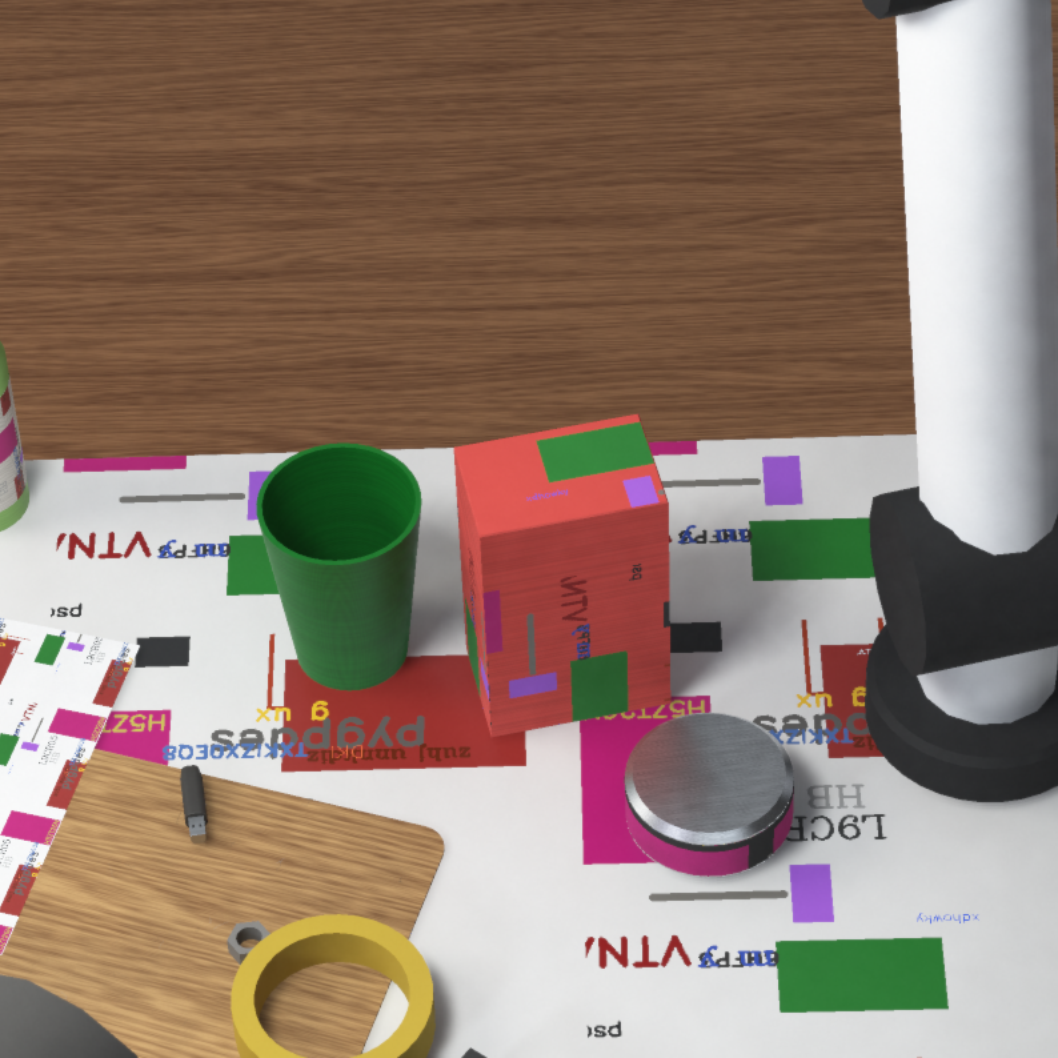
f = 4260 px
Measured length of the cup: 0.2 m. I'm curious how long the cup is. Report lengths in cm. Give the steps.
True span ≈ 20.0 cm (given)
There's nothing to calculate: the length is 20.0 cm.
